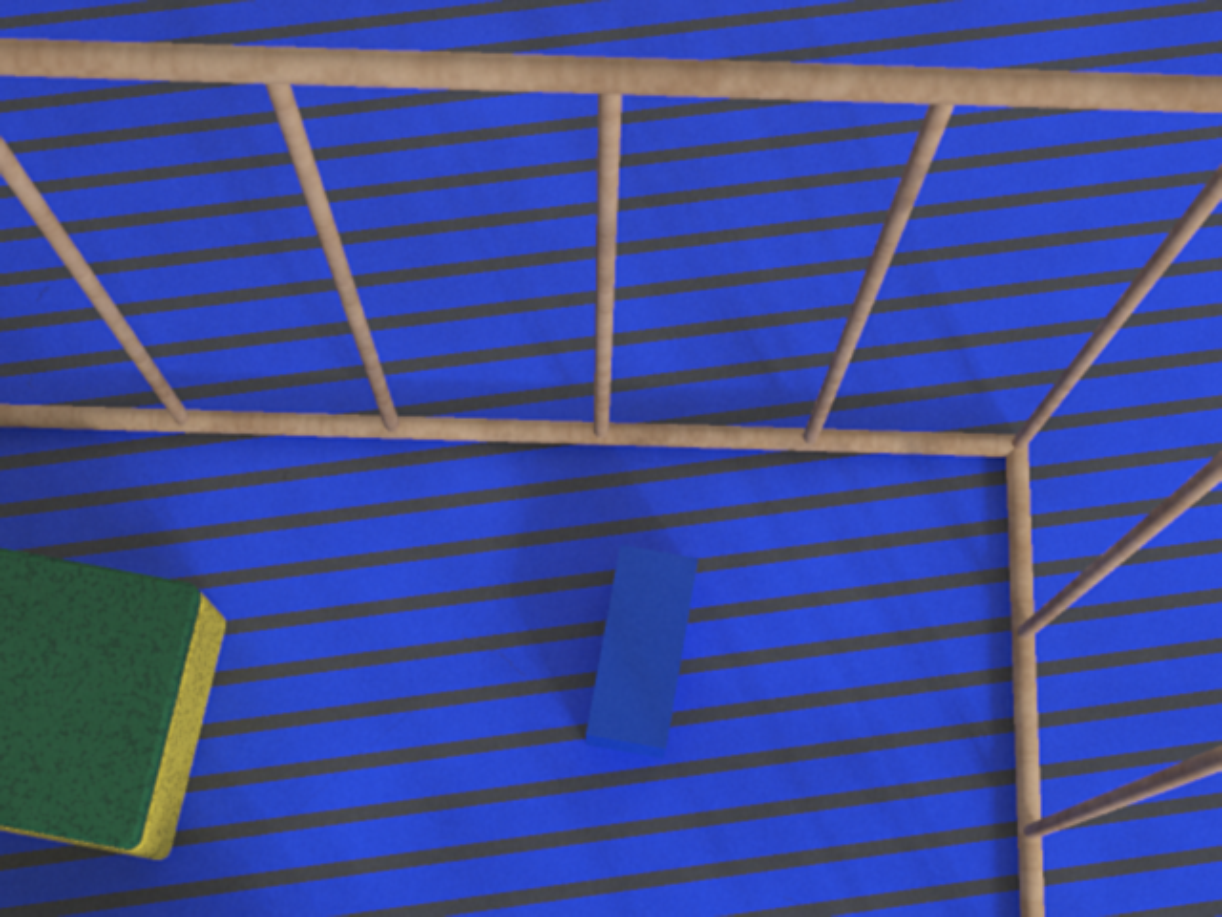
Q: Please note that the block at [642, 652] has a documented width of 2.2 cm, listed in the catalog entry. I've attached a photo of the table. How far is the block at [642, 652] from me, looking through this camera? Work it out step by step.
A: Physical span: about 2.2 cm (as stated)
Edge pixels: (602, 644), (681, 658)
Span in the image = sqrt((681 - 602)^2 + (658 - 644)^2) = 80 px
Focal length: about 1900 px
Distance from the camera = focal length * physical span / span in the image = 1900 * 2.2 / 80 = 52.2 cm
